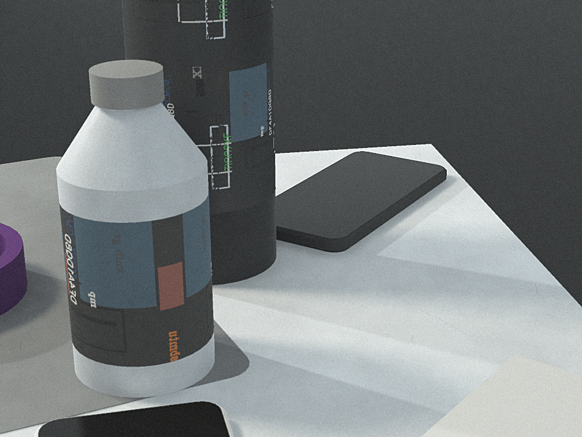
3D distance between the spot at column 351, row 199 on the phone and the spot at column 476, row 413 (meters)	0.296
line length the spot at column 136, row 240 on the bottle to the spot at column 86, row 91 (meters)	3.028
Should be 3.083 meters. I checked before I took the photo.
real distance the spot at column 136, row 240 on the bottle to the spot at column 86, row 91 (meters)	3.083
